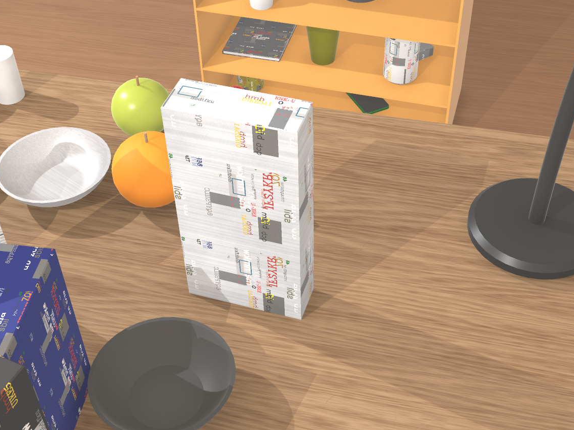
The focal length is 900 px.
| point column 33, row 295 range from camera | 559 mm |
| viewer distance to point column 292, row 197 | 630 mm |
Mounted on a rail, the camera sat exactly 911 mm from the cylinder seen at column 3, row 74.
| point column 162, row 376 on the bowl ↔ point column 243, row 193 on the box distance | 158 mm |
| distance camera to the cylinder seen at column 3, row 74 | 911 mm |
